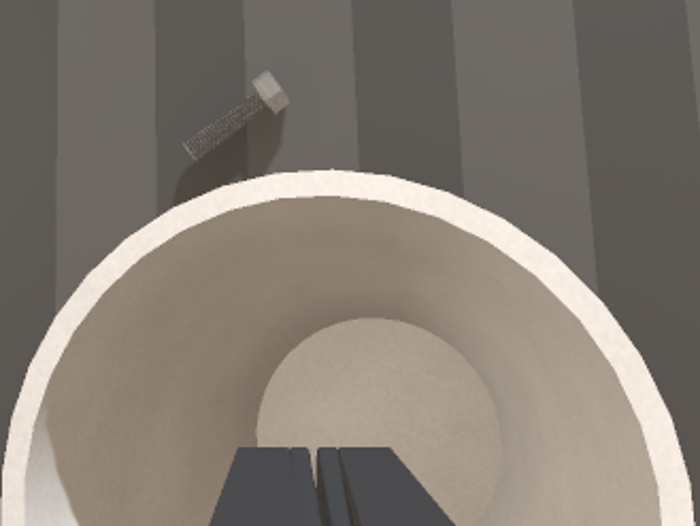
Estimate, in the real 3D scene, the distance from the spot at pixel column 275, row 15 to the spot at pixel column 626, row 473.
127 mm
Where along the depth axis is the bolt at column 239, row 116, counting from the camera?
195 mm
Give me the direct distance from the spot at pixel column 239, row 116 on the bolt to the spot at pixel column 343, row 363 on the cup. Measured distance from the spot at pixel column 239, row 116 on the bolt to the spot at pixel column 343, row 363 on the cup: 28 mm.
28 mm
